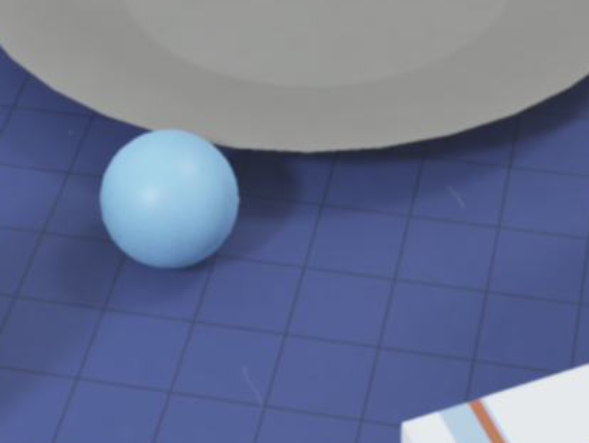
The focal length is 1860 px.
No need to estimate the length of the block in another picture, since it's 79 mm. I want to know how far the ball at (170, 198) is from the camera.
approx. 519 mm
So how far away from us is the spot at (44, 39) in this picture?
approx. 596 mm
